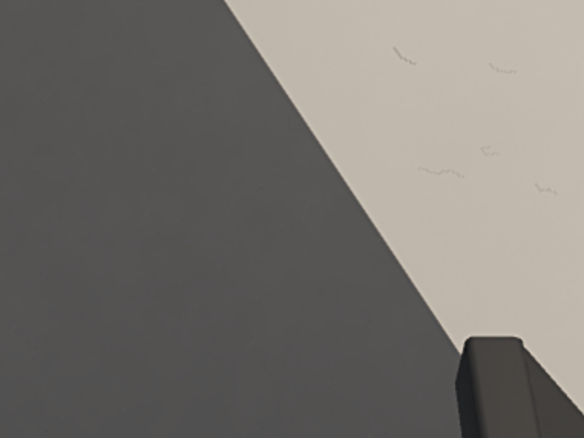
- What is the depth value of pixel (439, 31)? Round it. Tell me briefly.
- In camera coordinates, pixel (439, 31) has a depth of 8in.
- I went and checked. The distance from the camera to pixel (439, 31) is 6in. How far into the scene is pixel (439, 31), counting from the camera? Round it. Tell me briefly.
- Along the camera's viewing axis, pixel (439, 31) is 6in out.
